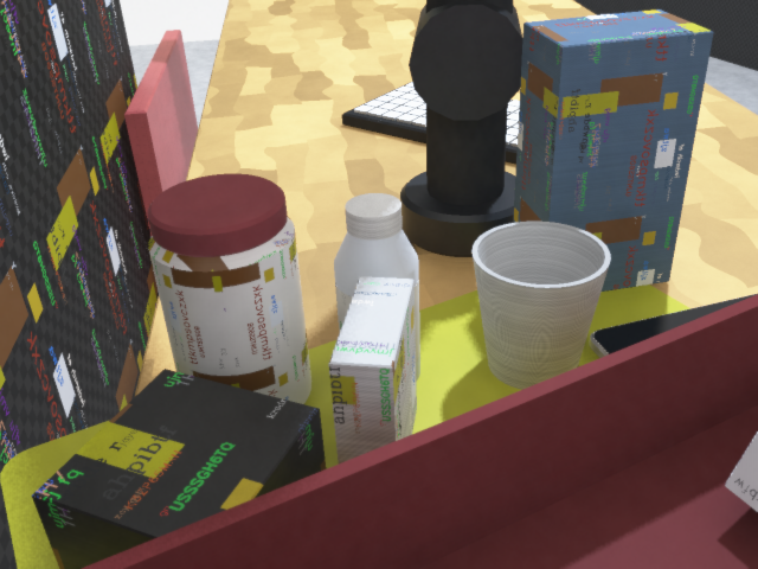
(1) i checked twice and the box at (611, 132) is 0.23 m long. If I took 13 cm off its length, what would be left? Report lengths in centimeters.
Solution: It works out to 10 cm.
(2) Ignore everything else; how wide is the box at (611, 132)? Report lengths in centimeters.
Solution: 13.9 cm wide.
